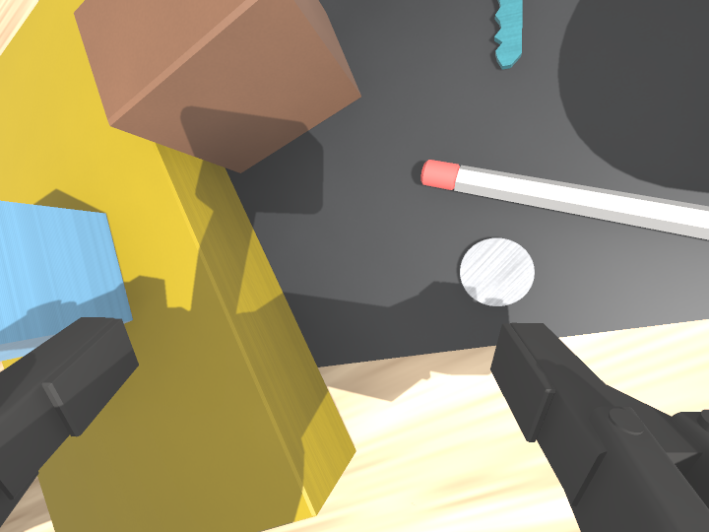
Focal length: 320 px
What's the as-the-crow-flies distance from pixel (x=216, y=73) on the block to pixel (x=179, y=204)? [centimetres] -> 4 centimetres
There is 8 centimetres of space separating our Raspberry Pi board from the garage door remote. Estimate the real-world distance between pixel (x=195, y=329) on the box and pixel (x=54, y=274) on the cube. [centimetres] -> 5 centimetres
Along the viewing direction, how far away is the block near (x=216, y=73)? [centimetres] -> 9 centimetres
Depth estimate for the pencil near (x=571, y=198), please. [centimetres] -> 9 centimetres
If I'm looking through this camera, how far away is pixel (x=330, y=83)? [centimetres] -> 11 centimetres
